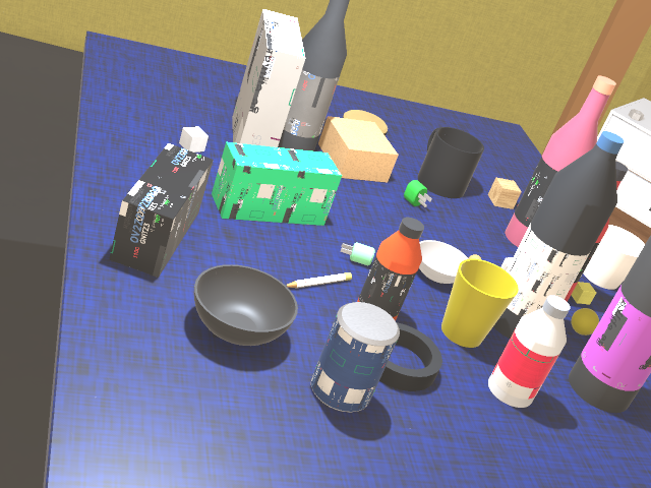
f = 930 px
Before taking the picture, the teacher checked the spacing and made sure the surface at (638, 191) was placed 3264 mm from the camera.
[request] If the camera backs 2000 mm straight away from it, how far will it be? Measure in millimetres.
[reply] 5264 mm
